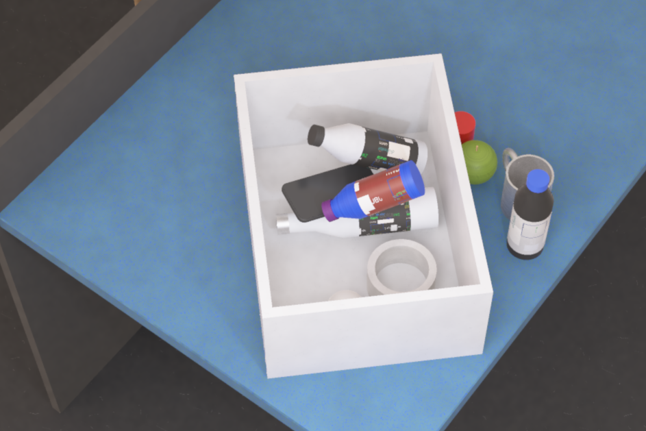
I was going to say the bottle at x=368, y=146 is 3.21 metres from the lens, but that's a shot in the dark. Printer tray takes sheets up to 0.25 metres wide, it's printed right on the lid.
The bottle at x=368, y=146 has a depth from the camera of 2.11 metres.
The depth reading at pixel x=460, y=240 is 2.07 metres.
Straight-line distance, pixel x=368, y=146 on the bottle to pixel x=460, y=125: 0.18 metres.
